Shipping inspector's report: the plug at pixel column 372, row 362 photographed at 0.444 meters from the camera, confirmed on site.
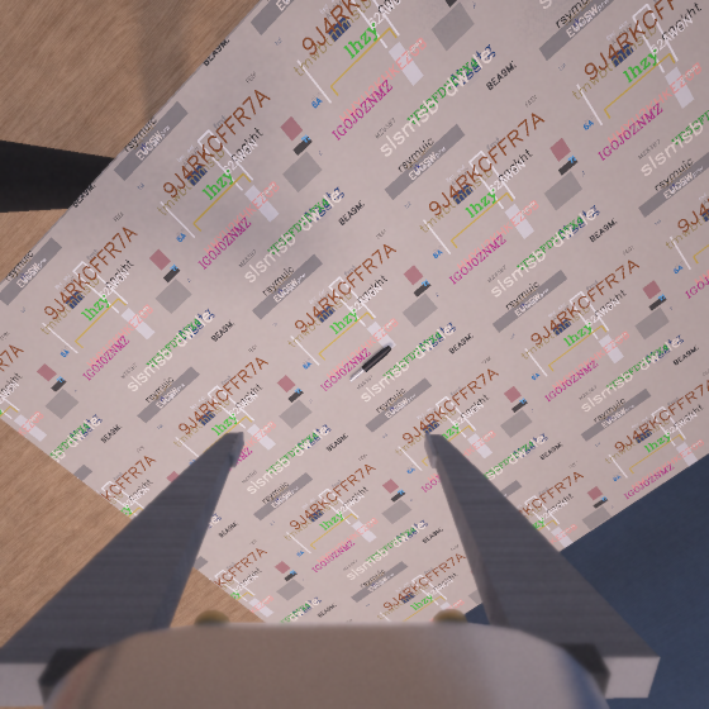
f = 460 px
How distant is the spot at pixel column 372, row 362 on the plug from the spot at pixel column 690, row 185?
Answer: 0.321 meters
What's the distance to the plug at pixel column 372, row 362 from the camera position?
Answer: 0.444 meters
